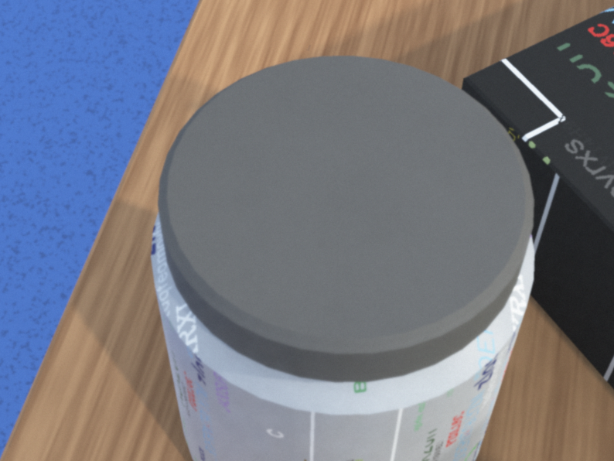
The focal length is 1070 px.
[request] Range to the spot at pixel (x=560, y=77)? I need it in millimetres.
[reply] 294 millimetres
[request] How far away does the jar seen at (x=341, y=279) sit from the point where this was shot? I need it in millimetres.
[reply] 202 millimetres
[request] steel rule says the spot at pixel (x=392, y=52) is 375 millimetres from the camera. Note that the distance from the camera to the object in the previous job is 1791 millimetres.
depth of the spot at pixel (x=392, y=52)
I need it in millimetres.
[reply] 375 millimetres
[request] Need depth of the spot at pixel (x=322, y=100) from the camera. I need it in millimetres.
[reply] 228 millimetres
